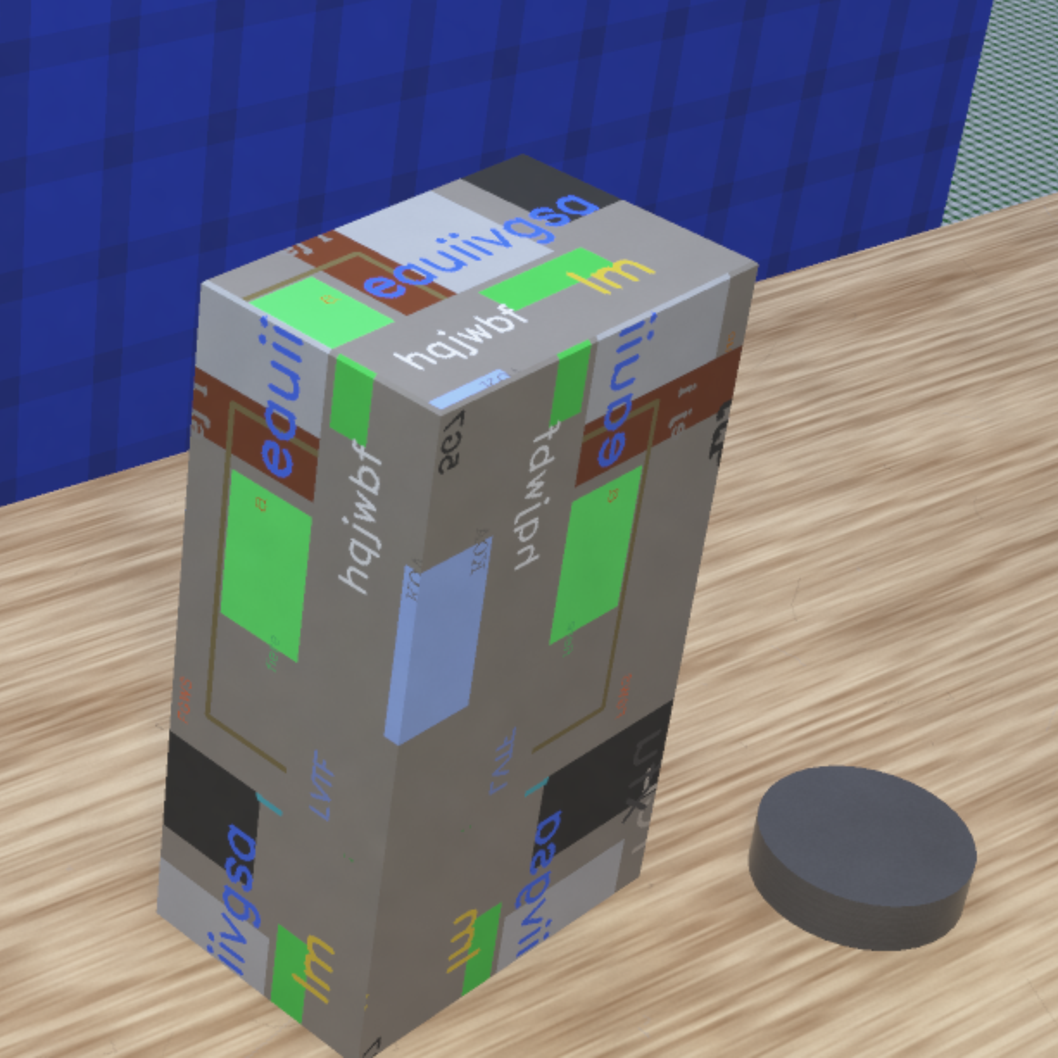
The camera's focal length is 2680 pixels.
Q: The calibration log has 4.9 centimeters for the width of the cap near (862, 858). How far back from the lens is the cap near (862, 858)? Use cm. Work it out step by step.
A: Real size = 4.9 cm (as stated)
Opposite edges: (754, 827), (967, 888)
Size in the image = √((967 - 754)² + (888 - 827)²) = 222 px
Depth = focal length · real size / size in the image = 2680 · 4.9 / 222 = 59.2 cm
